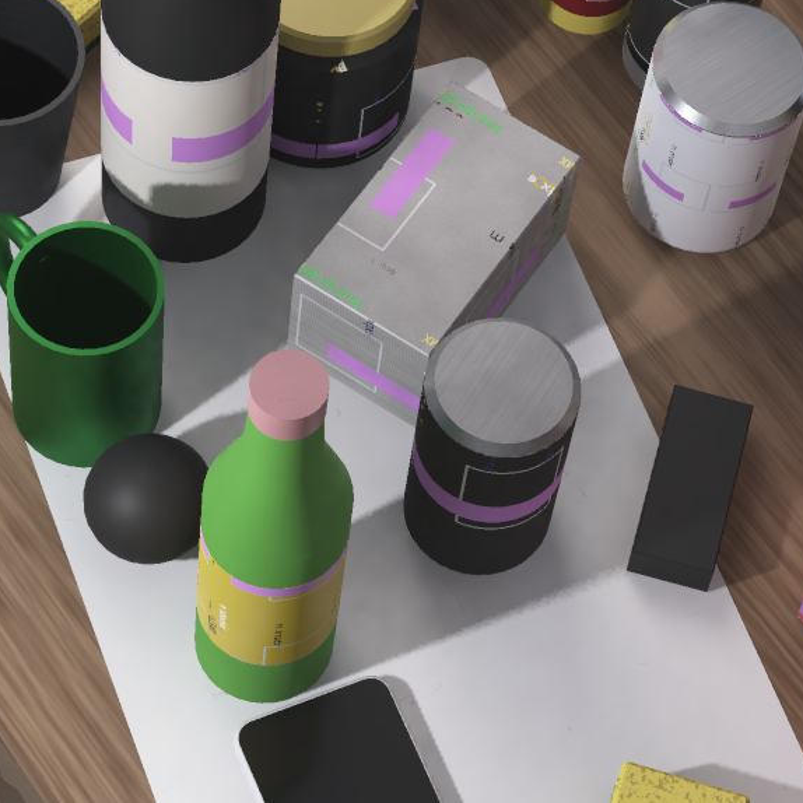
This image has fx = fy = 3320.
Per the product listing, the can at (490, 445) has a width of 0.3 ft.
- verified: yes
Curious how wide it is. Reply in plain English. I'll go with the given 0.3 ft.
